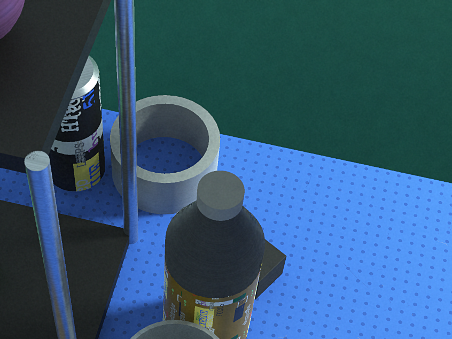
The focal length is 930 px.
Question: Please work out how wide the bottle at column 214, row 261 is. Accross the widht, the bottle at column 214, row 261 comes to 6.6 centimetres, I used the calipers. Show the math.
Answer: Physical size = 6.6 cm (given)
Answer: 6.6 cm
